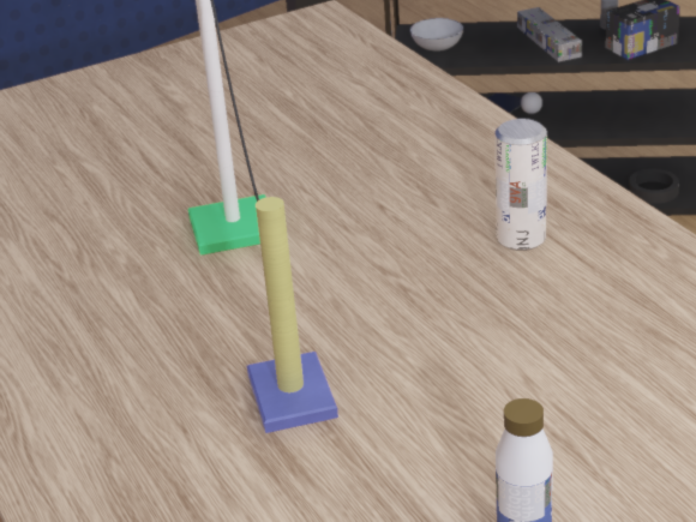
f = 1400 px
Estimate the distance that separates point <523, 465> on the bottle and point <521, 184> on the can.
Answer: 45.1 centimeters
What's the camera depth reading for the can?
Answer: 143.4 centimeters
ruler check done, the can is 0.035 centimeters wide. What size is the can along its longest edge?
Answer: 14 centimeters
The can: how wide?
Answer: Roughly 5.1 centimeters. The 0.035 centimeters figure must have the wrong number or unit.
